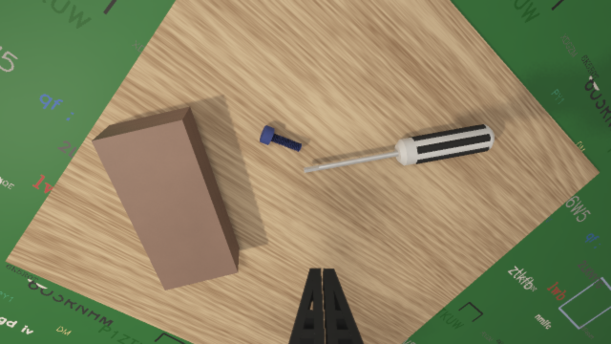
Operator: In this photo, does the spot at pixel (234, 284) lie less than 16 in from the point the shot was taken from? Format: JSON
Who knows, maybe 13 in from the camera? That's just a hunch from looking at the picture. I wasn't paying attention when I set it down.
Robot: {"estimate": true}
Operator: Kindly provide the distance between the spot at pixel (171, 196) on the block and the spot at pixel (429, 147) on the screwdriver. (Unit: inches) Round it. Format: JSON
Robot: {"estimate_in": 6}
